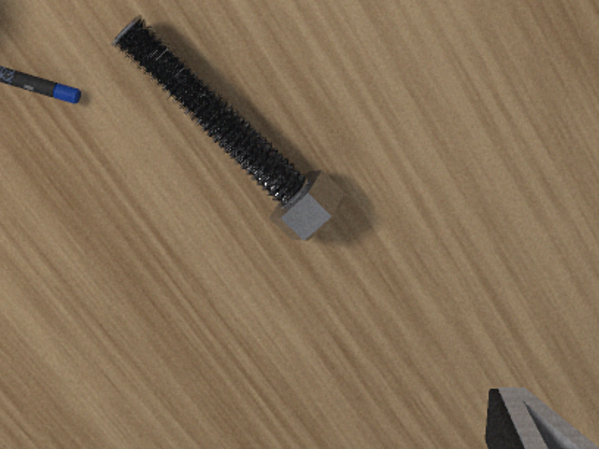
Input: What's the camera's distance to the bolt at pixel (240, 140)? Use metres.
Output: 0.346 m
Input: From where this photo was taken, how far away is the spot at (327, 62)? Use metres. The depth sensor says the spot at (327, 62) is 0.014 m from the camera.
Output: It looks closer to 0.352 m, so I'd double-check that 0.014 m.
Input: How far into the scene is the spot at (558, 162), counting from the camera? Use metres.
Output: 0.367 m
